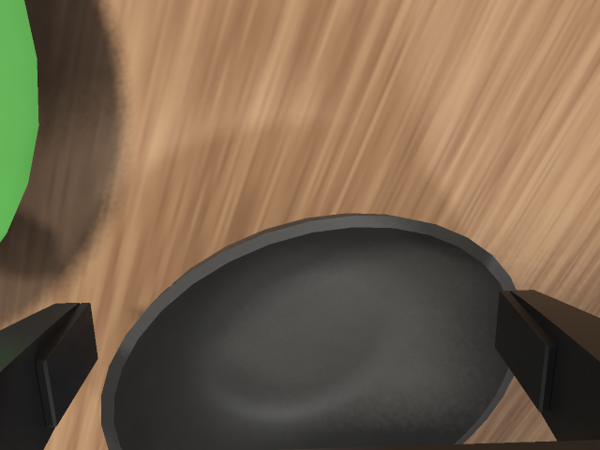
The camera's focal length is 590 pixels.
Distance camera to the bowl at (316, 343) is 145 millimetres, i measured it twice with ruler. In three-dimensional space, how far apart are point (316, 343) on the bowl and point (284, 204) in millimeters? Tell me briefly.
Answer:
From point (316, 343) on the bowl to point (284, 204) it is 40 millimetres.
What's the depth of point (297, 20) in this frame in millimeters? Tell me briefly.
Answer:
The distance between the lens and point (297, 20) is 104 millimetres.
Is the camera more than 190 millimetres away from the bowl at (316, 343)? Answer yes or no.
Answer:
no
